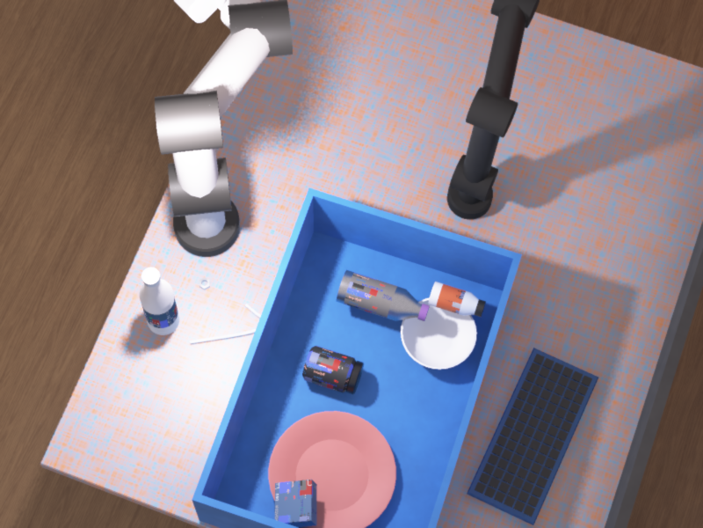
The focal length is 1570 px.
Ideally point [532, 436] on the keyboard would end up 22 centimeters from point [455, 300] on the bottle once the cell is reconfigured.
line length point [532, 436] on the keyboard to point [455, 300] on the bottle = 28 centimeters
